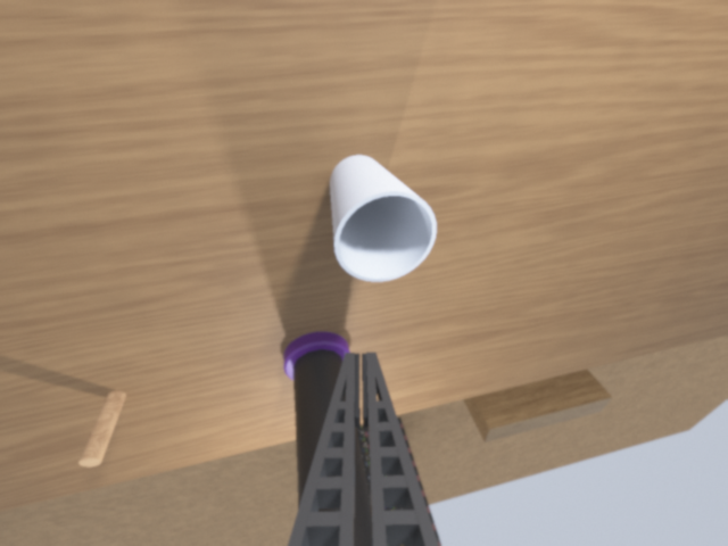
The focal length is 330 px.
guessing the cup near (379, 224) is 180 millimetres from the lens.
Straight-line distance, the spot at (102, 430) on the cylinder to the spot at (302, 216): 337 millimetres.
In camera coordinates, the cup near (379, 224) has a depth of 298 millimetres.
